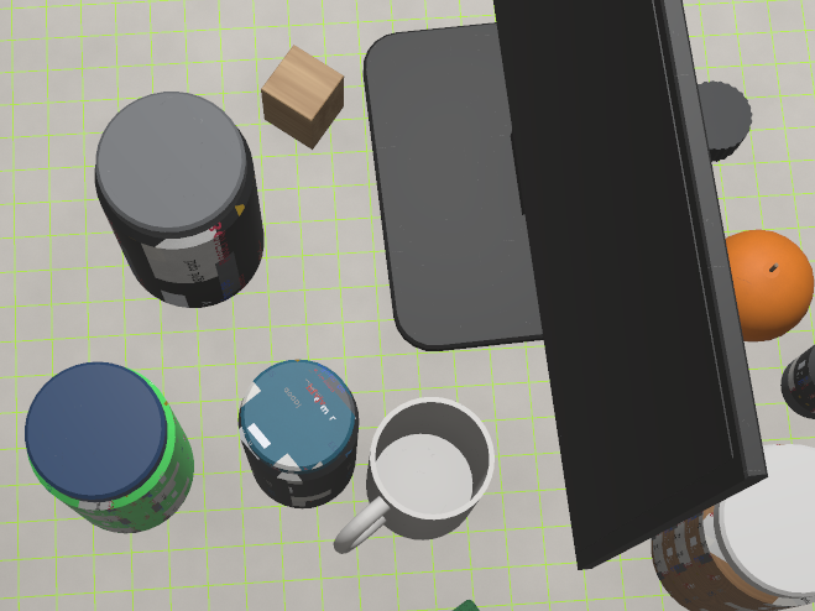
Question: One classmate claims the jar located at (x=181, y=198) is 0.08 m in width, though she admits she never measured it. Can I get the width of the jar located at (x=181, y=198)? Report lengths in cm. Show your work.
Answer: Depth ≈ 76.0 cm
Edge pixels: (114, 231), (253, 166)
Apparent span = √((253 − 114)² + (231 − 166)²) = 153 px
Focal length ≈ 1370 px
True span = depth × apparent span / focal length = 76.0 × 153 / 1370 = 8.5 cm
